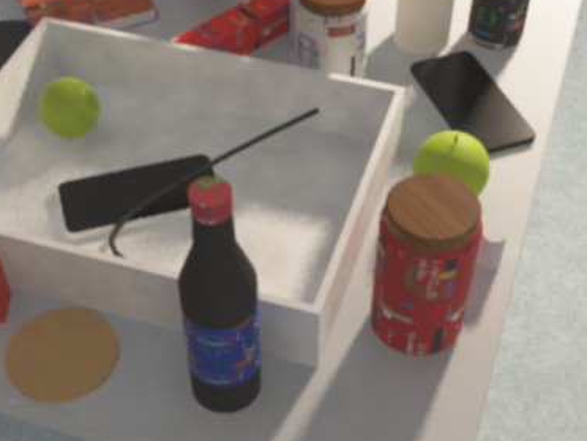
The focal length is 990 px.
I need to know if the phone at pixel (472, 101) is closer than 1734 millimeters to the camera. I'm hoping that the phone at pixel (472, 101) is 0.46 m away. Yes.
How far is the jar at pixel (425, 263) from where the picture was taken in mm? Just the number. 768
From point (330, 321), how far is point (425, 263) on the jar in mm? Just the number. 130
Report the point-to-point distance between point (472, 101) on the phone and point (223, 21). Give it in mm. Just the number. 293
